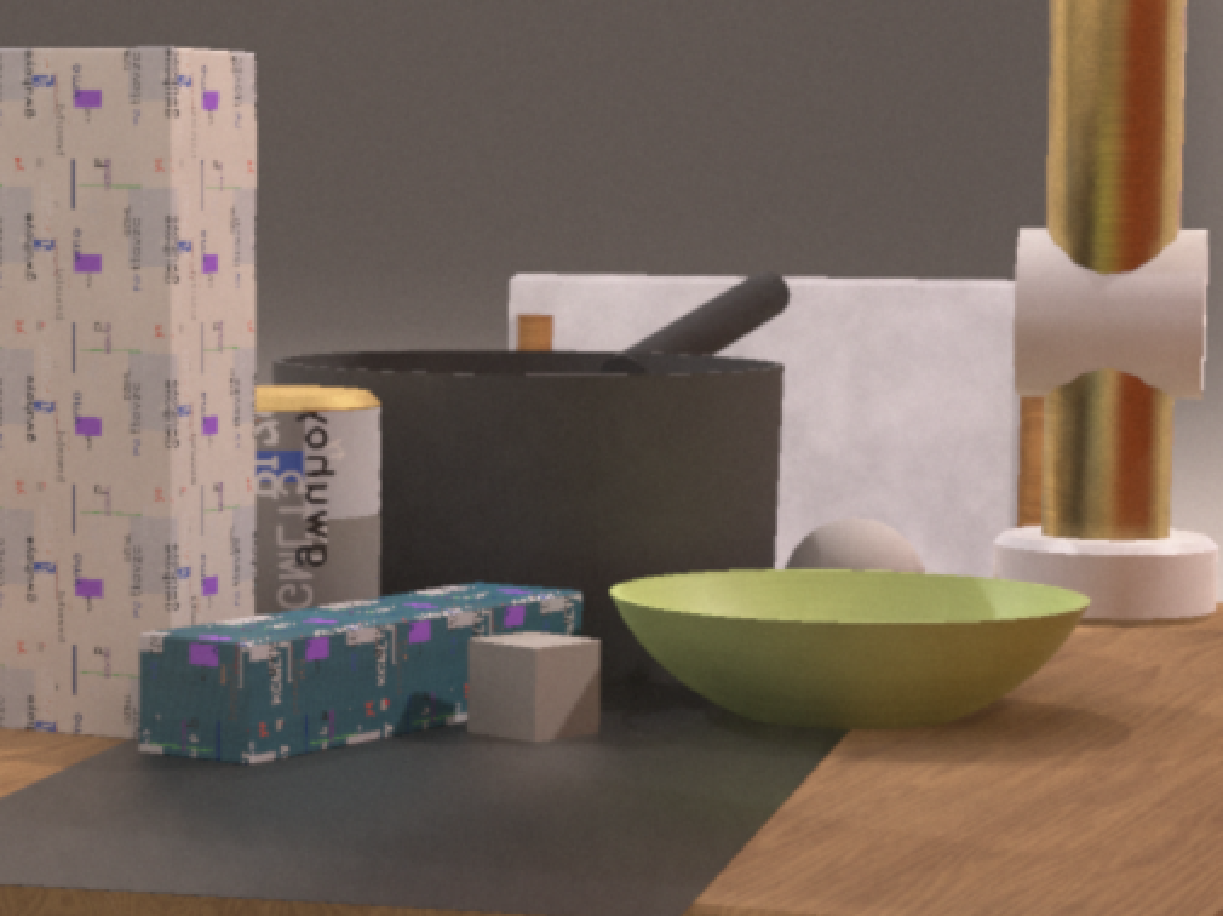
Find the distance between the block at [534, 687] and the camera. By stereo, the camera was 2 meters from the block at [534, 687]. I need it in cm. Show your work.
Depth = 200.0 cm (as stated)
No estimate is needed, so the answer is 200.0 cm.
